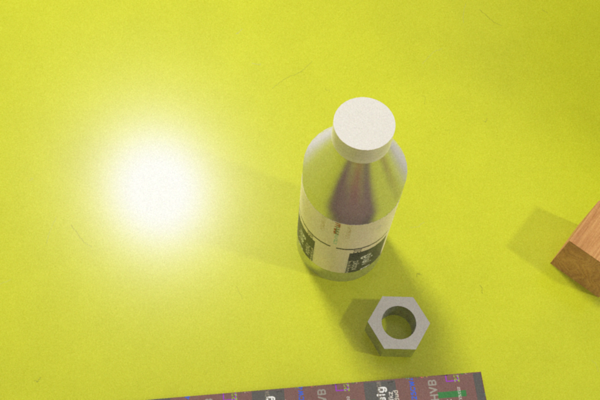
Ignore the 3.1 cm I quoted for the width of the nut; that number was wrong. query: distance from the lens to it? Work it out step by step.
Actual size ≈ 3.2 cm
Endpoints: (372, 313), (420, 340)
Apparent size = √((420 − 372)² + (340 − 313)²) = 55 px
Focal length ≈ 780 px
Depth = focal length × actual size / apparent size = 780 × 3.2 / 55 = 45.4 cm
